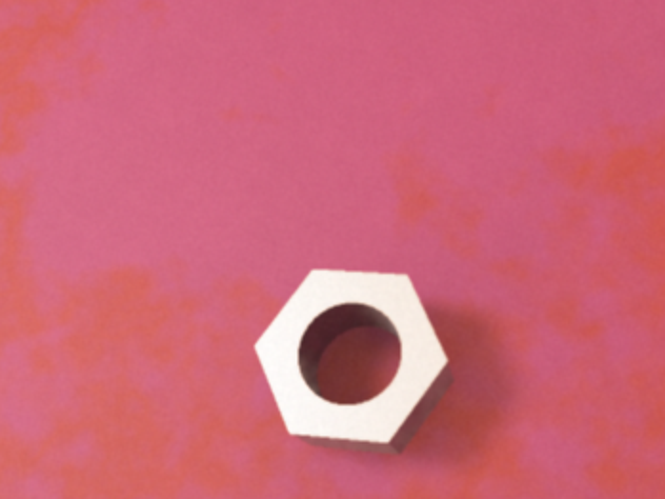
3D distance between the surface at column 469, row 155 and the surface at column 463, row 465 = 0.08 m
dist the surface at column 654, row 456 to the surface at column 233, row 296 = 0.111 m
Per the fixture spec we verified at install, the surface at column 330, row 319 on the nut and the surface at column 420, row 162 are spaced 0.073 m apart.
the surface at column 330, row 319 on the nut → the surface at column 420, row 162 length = 0.073 m
